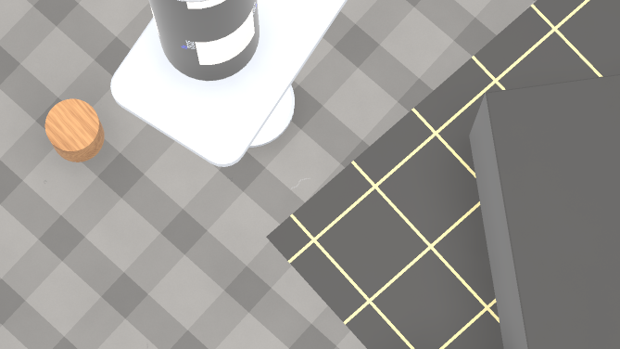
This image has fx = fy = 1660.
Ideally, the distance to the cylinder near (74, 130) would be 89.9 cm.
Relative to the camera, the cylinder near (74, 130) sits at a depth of 101.8 cm.
